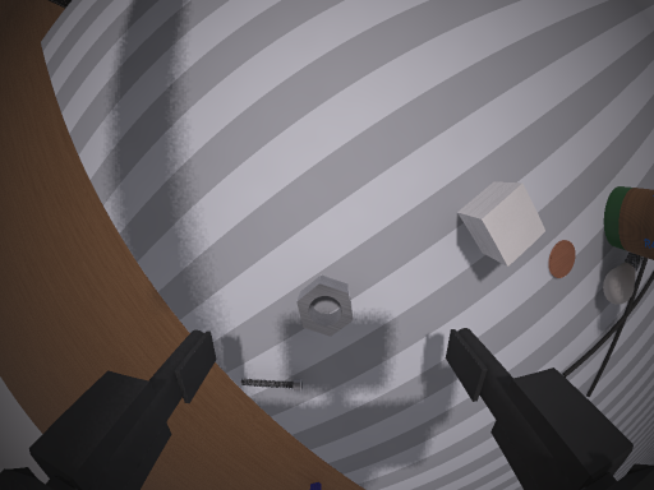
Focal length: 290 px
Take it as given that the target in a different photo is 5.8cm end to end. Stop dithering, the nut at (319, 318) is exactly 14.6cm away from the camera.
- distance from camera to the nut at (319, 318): 14.6cm
